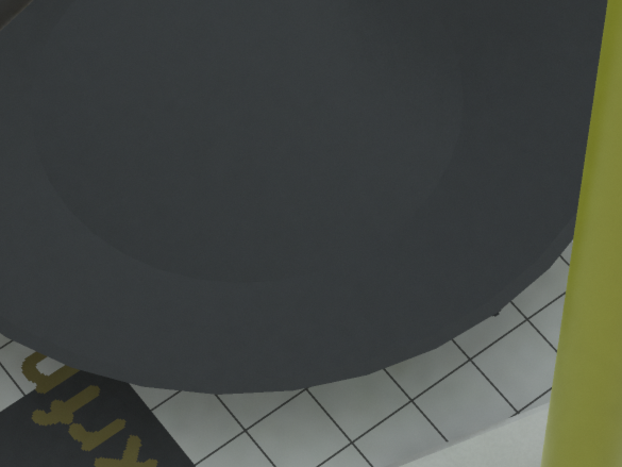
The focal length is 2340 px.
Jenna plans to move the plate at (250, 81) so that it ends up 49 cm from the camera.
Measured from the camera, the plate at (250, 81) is 51.6 cm away.
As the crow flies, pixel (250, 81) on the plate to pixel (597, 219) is 19.3 cm.
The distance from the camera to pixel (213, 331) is 47.4 cm.
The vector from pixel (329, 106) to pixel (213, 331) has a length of 6.5 cm.
